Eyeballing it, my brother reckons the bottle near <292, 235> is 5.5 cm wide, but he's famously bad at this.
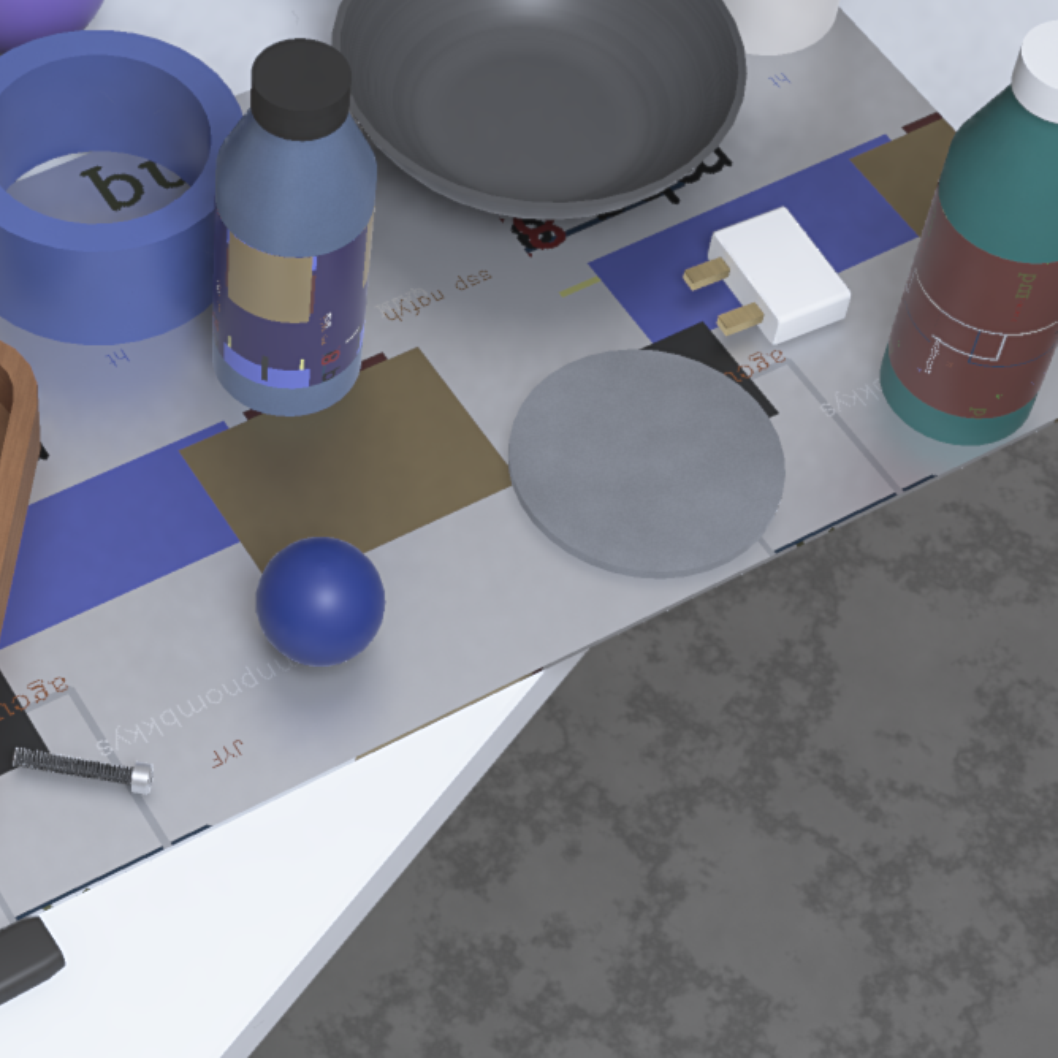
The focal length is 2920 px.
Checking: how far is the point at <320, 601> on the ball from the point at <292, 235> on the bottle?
about 11.2 cm
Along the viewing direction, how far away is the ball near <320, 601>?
about 87.7 cm
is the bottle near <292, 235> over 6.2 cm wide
no
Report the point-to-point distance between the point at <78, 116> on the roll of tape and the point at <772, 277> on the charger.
about 24.5 cm
